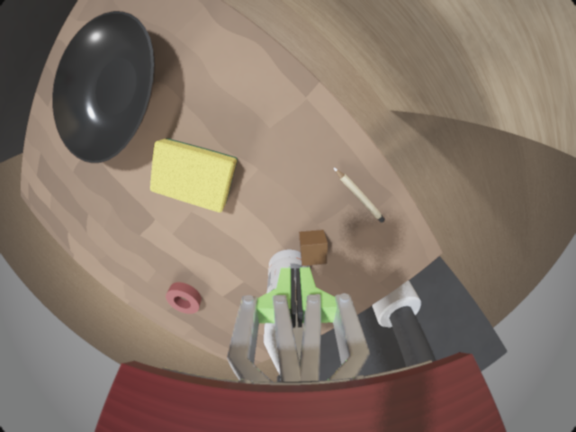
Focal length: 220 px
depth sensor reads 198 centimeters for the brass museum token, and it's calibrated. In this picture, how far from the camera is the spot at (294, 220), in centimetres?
about 27.6 centimetres

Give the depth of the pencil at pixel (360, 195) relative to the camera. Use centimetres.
about 25.3 centimetres

